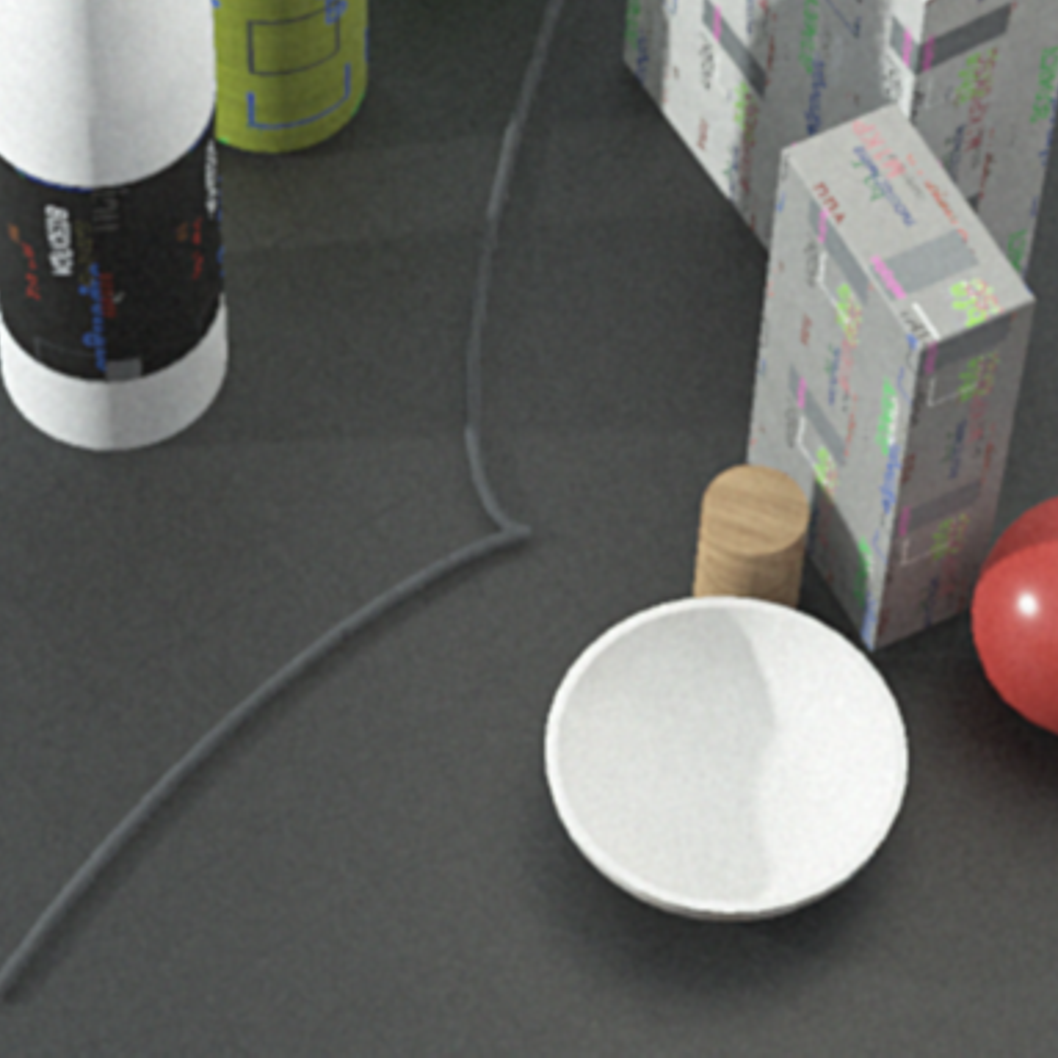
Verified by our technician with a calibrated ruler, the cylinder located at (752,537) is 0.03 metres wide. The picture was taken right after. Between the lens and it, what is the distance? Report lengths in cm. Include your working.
Physical span ≈ 3.0 cm (from the question)
Edge pixels: (703, 528), (802, 540)
Span in pixels = √((802 - 703)² + (540 - 528)²) = 100 px
Focal length ≈ 5100 px
Distance from the camera = focal length × physical span / span in pixels = 5100 × 3.0 / 100 = 153.0 cm
